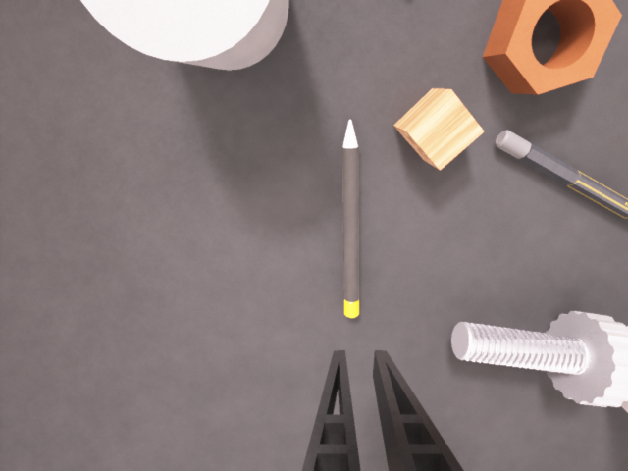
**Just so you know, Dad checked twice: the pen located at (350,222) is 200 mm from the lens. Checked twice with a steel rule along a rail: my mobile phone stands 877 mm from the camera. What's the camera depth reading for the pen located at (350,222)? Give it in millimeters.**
200 mm

